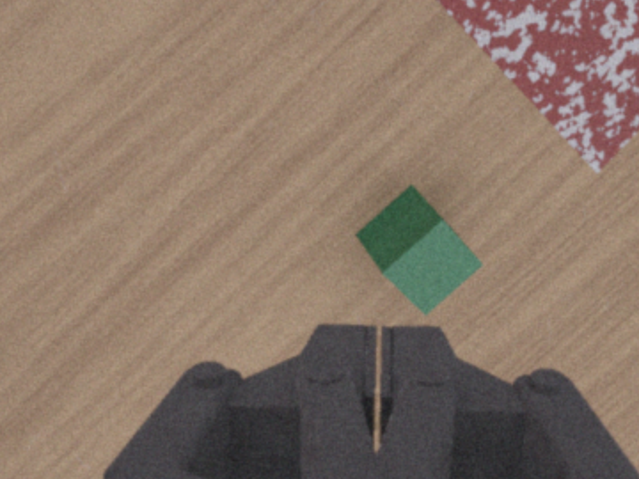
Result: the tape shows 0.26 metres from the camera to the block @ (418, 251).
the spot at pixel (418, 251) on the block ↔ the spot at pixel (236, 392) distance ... 0.148 metres
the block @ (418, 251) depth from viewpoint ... 0.26 metres
